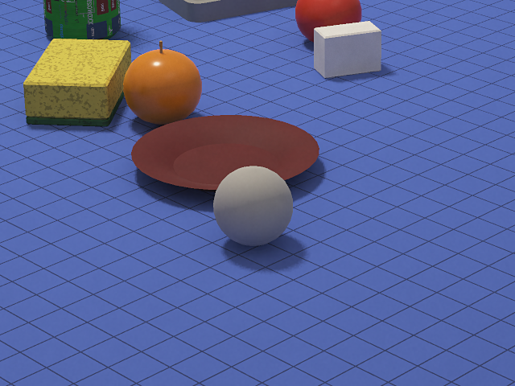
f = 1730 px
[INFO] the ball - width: 5.5 cm
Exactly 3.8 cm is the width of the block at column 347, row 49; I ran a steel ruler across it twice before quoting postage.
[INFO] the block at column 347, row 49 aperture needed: 3.8 cm
